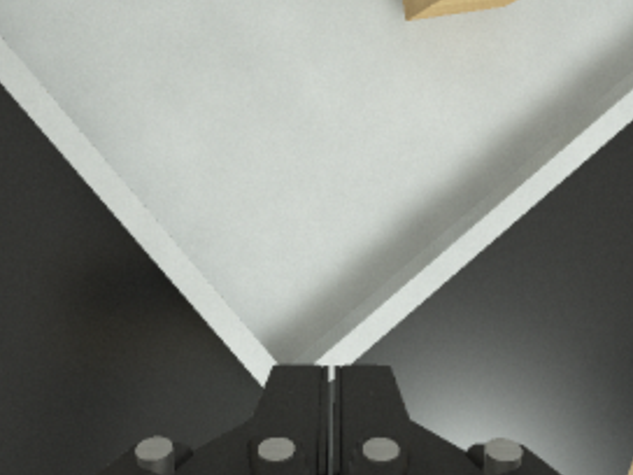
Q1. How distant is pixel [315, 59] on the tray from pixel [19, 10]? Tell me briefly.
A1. Close to 8.3 cm.

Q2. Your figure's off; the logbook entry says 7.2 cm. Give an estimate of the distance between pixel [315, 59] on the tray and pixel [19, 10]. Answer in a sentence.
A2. It's 7.2 cm, as stated.

